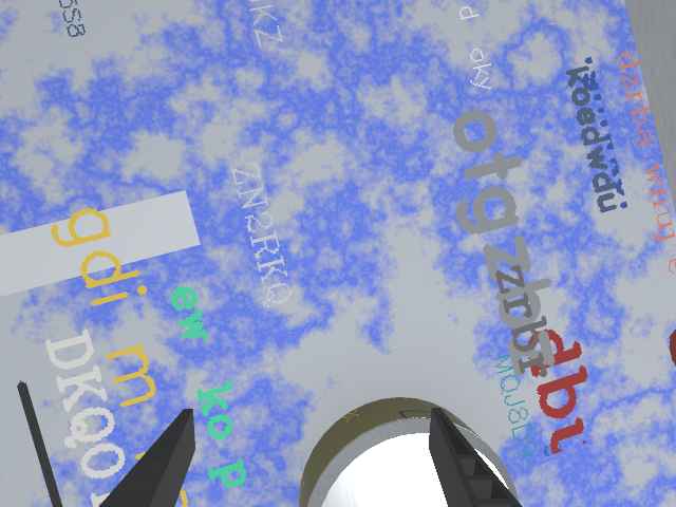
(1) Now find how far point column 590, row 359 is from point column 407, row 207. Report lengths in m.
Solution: About 0.113 metres
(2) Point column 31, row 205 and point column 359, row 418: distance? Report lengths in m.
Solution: About 0.157 metres
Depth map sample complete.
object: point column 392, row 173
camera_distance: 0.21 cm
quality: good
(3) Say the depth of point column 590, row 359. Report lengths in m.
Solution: About 0.223 metres
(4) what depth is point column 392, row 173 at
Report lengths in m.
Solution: About 0.21 metres, going by the photo. Is 0.21 cm a typo?
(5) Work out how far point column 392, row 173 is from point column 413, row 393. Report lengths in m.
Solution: About 0.098 metres
